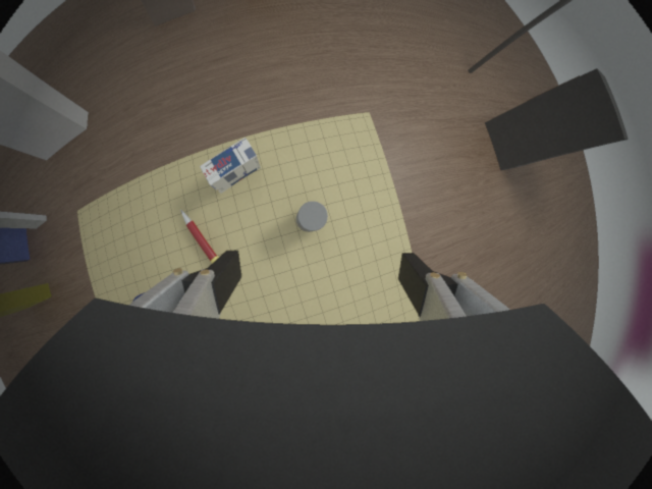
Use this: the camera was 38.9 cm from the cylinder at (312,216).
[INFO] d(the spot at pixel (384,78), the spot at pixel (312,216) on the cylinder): 146.8 cm
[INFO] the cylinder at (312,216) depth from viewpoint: 38.9 cm
